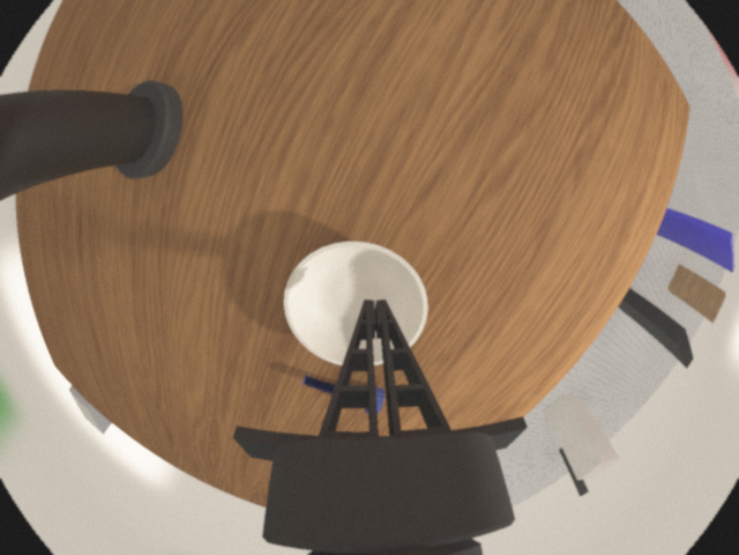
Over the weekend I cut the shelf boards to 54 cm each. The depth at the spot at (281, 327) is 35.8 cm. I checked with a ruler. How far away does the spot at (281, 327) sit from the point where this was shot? 35.8 cm
